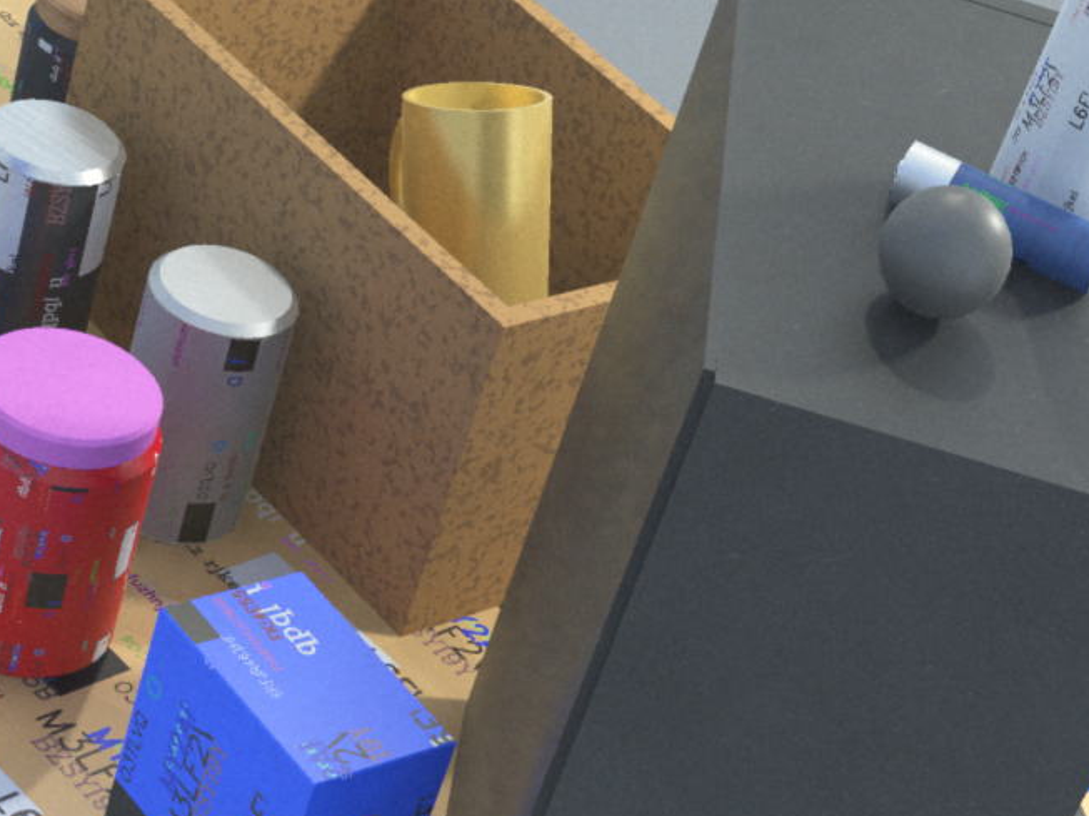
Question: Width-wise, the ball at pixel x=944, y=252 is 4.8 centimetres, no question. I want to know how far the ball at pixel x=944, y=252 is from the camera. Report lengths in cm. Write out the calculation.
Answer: Actual size ≈ 4.8 cm (your figure)
Endpoints: (879, 251), (1011, 251)
Size in the image = 1011 − 879 = 132 px
Focal length ≈ 3100 px
Distance from the camera = focal length × actual size ÷ size in the image = 3100 × 4.8 ÷ 132 = 112.7 cm
